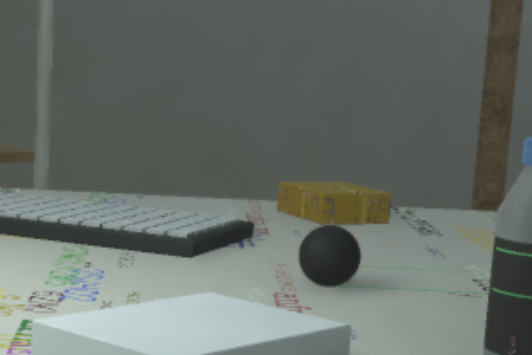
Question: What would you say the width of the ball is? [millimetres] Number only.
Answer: 41

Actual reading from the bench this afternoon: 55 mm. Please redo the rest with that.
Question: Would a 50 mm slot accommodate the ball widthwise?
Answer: no

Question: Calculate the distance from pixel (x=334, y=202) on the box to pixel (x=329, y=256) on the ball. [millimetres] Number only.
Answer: 445

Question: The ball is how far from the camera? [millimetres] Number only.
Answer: 1245

